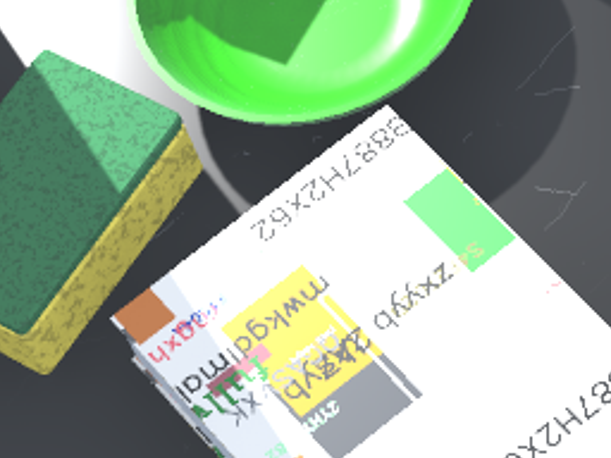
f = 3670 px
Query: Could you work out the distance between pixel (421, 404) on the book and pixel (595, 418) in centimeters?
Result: 5.7
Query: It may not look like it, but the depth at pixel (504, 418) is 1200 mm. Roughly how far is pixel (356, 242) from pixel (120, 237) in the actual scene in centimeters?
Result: 8.9
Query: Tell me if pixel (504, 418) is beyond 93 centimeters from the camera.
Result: Yes
